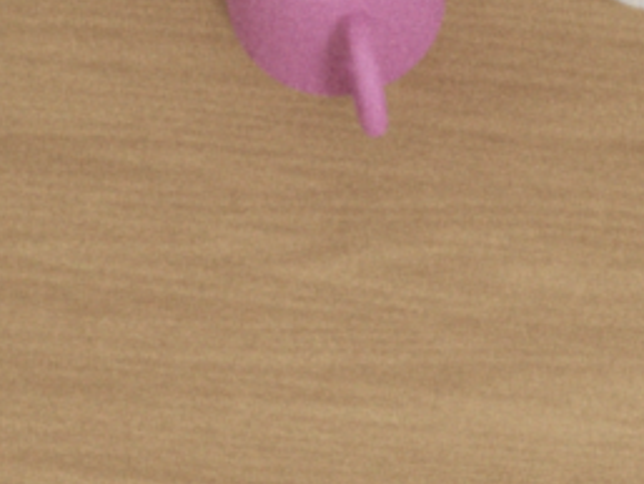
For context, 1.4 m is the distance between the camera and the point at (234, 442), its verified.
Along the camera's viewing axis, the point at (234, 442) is 1.4 m out.
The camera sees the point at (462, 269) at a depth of 1.4 m.
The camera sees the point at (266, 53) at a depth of 1.4 m.
